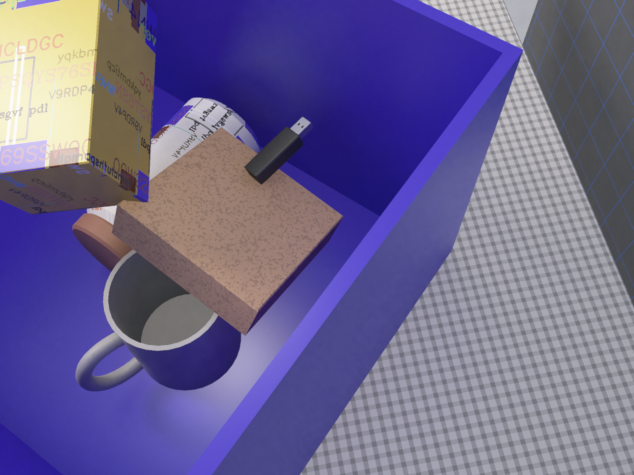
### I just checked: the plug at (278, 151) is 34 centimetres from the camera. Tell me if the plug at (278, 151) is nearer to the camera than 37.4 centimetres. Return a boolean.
True

